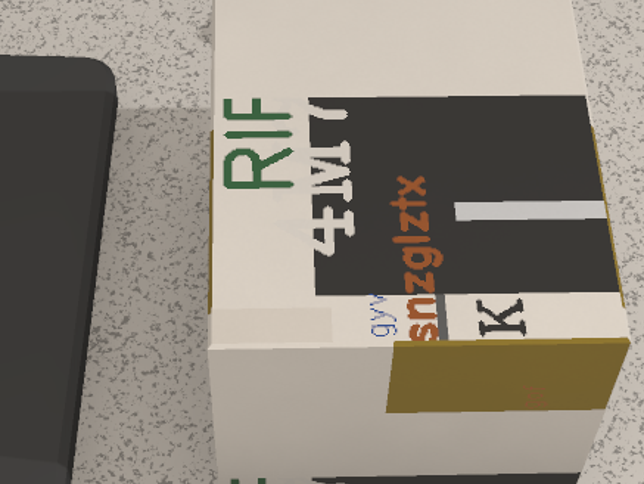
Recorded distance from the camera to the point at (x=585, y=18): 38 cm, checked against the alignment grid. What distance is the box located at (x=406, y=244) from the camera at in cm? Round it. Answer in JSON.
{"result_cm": 26}
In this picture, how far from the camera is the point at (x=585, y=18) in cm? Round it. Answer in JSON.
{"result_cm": 38}
